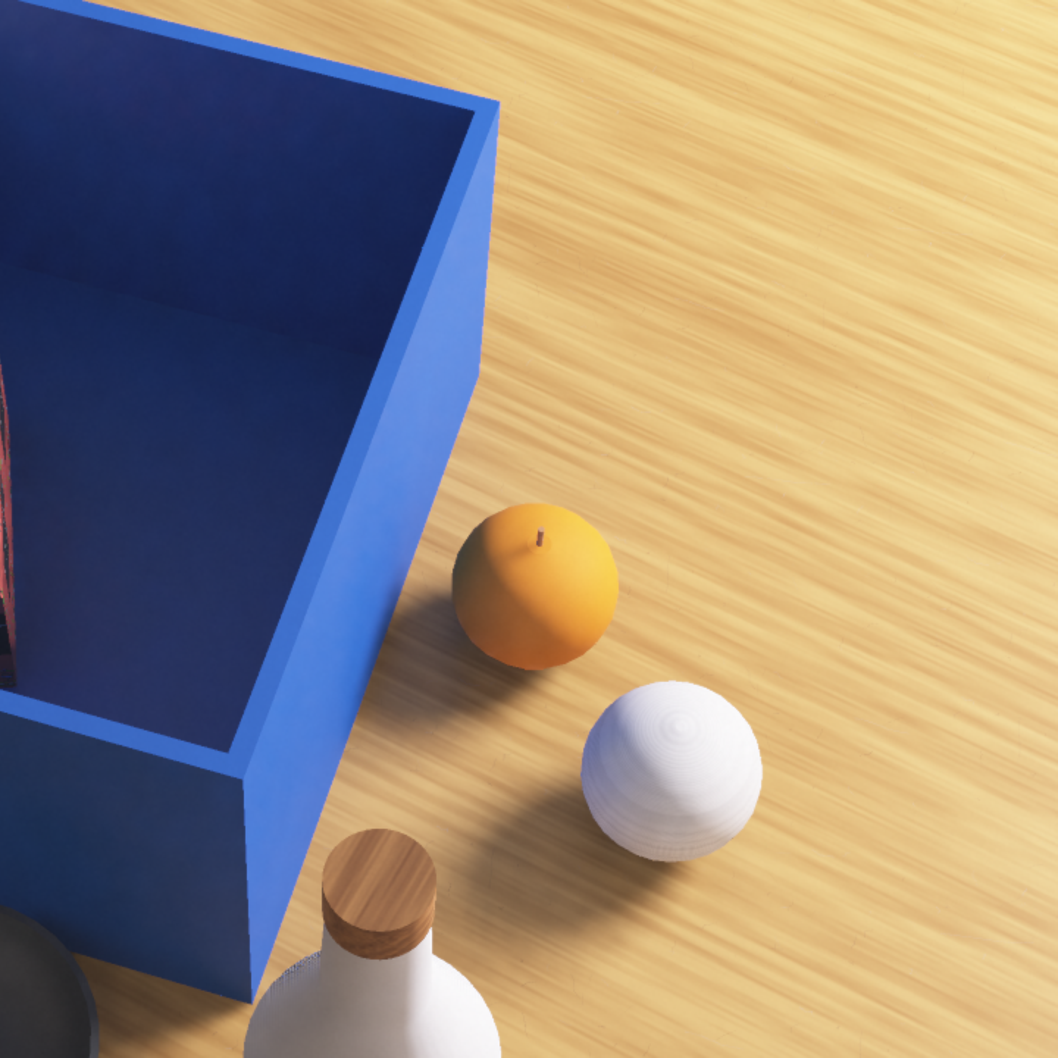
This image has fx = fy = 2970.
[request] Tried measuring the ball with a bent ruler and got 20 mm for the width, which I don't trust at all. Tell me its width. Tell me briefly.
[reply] Width-wise, the ball comes in at 66 mm.
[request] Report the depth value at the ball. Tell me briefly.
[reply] The ball is at a depth of 1068 mm.
